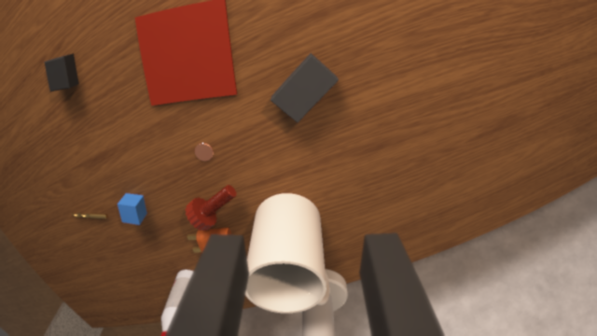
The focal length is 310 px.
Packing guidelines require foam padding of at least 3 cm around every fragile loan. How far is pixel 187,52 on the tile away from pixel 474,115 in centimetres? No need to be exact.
31 cm.
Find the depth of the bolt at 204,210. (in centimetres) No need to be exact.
34 cm.
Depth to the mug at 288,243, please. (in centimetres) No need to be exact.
28 cm.
